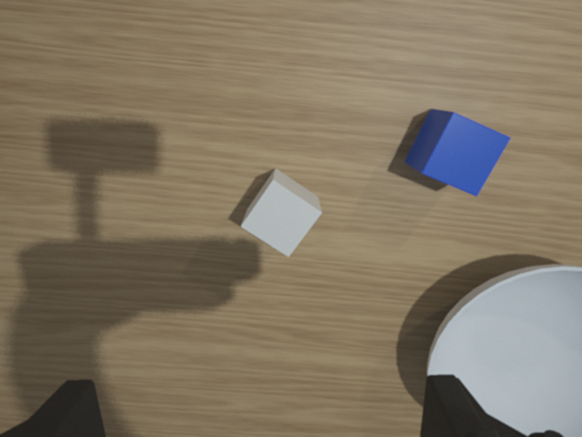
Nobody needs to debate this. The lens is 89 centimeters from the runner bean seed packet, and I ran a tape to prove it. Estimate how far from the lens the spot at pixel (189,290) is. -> 35 centimeters
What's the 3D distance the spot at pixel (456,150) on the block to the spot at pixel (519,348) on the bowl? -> 22 centimeters
